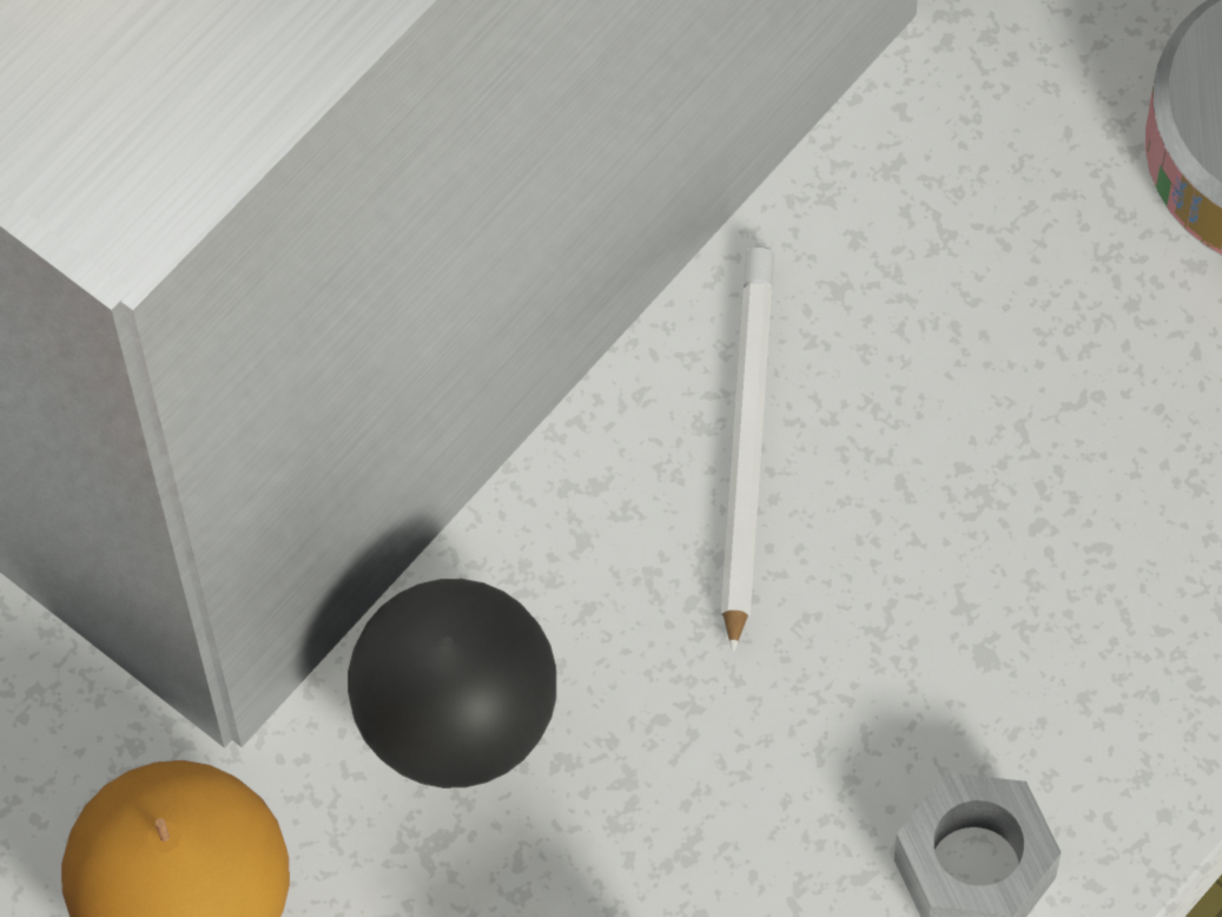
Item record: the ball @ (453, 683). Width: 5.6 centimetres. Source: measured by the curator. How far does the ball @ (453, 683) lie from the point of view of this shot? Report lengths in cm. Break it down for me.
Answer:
Real size = 5.6 cm, as given
Endpoints: (348, 683), (556, 683)
Size in pixels = 556 - 348 = 208 px
Focal length ≈ 4440 px
Depth = focal length · real size / size in pixels = 4440 · 5.6 / 208 = 119.5 cm
